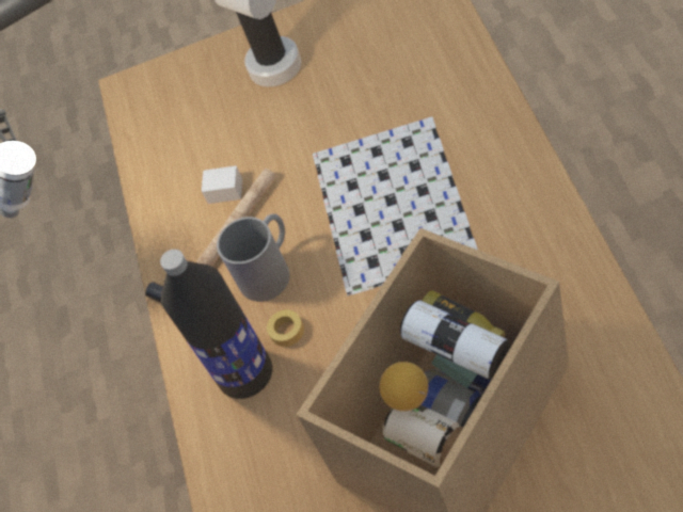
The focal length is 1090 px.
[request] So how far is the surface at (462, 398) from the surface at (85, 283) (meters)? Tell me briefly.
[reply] That's roughly 1.56 m.
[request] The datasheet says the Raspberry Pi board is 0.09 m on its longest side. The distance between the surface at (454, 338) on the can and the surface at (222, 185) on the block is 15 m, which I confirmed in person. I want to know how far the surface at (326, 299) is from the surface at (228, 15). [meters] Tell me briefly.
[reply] Roughly 1.74 m in a straight line.
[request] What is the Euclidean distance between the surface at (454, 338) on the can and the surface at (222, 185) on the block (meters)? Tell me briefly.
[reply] That 15 m doesn't fit this picture. I'd estimate 0.6 m.
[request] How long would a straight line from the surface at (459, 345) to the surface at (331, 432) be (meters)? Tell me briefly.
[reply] That's roughly 0.19 m.
